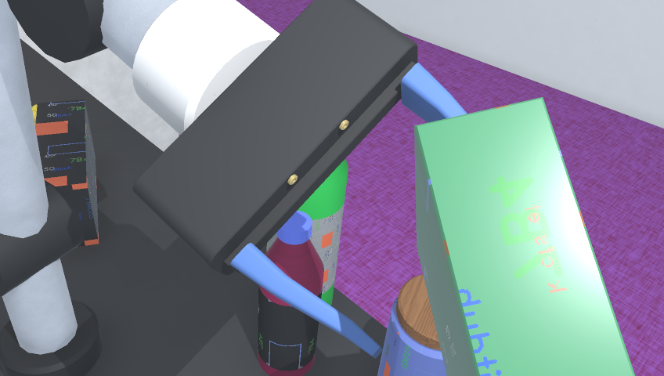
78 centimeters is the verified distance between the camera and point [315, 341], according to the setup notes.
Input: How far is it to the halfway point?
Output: 39 centimeters.
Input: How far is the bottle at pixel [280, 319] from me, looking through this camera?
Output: 72 centimeters.
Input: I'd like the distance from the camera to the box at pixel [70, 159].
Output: 91 centimeters.
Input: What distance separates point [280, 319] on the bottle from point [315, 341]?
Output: 8 centimeters.
